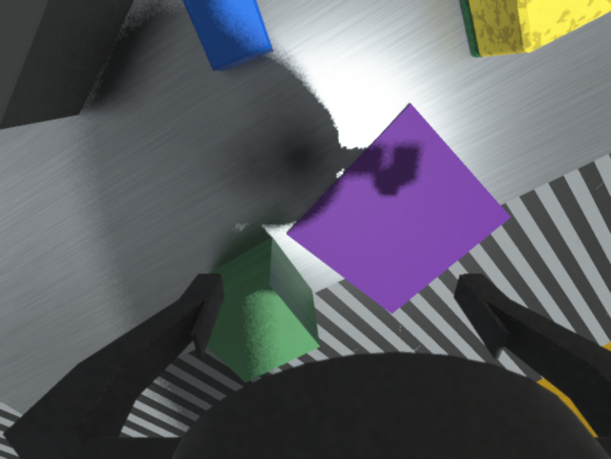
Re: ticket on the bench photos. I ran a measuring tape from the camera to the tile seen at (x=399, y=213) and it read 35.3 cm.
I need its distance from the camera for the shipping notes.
35.3 cm
